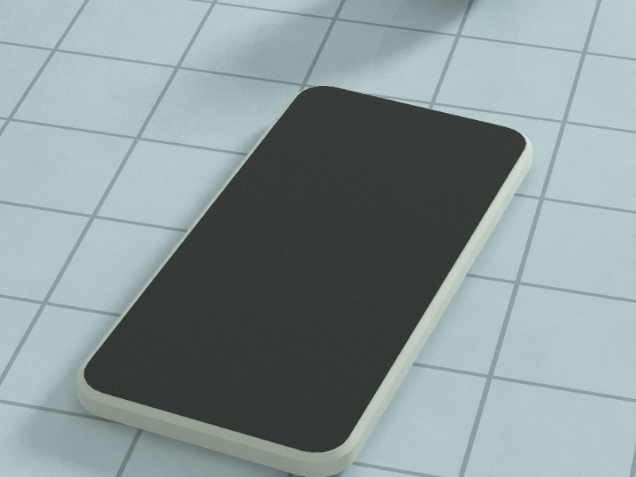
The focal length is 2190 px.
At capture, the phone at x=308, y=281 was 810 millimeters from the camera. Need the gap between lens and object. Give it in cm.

The depth is 81 centimetres.

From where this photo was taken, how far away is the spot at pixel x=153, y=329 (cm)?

That's 78.7 centimetres.

